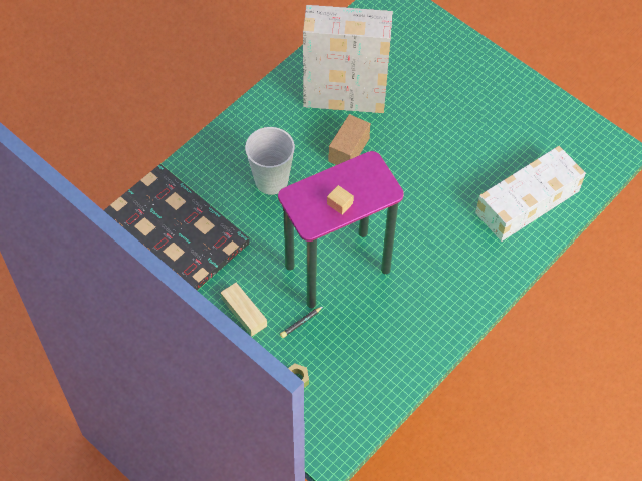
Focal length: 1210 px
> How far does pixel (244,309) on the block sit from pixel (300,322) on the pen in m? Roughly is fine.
0.1 m
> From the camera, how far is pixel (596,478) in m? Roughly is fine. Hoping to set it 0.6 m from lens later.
2.8 m
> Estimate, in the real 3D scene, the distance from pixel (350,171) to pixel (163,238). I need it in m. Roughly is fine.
0.4 m
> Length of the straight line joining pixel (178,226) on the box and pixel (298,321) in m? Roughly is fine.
0.3 m
